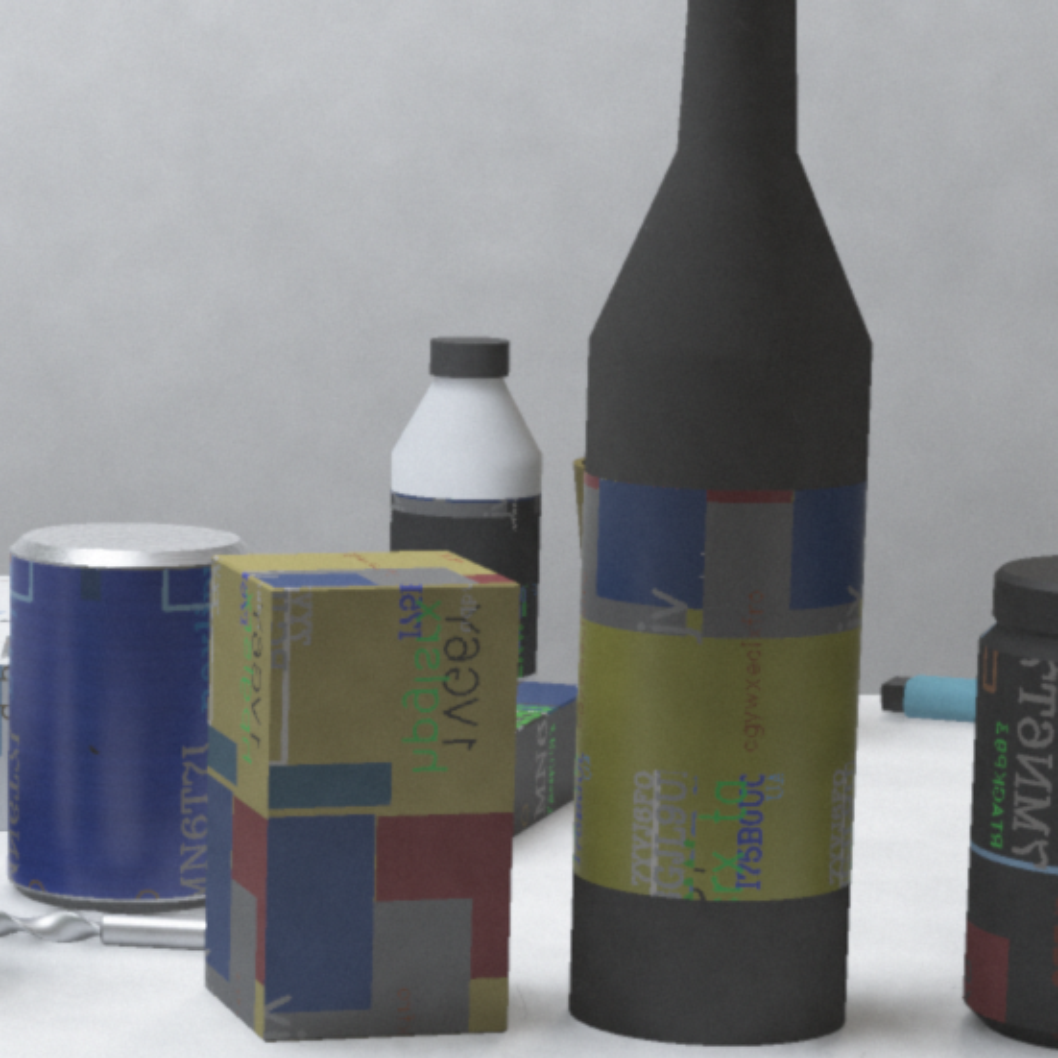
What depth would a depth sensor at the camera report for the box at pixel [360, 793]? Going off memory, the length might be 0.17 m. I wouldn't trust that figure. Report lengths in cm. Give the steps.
Real span ≈ 13.2 cm
Edges: (357, 1037), (365, 553)
Apparent span = √((365 - 357)² + (1037 - 553)²) = 484 px
Focal length ≈ 4770 px
Depth = focal length × real span / apparent span = 4770 × 13.2 / 484 = 130.1 cm
